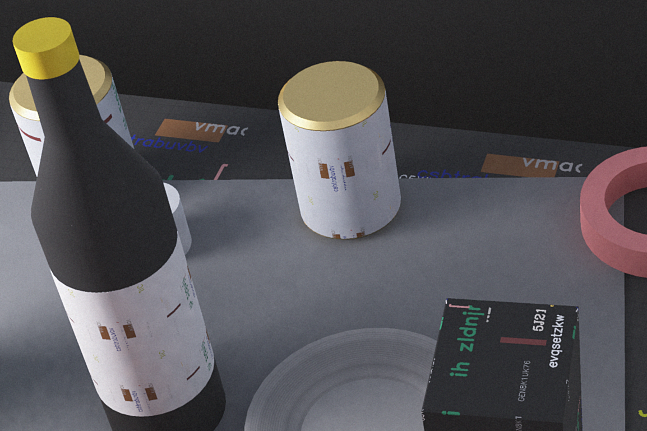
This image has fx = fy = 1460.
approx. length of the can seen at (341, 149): 5 in
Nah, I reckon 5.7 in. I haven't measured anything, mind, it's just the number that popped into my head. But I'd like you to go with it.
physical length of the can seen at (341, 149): 5 in
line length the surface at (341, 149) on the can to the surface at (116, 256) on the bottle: 8.9 in
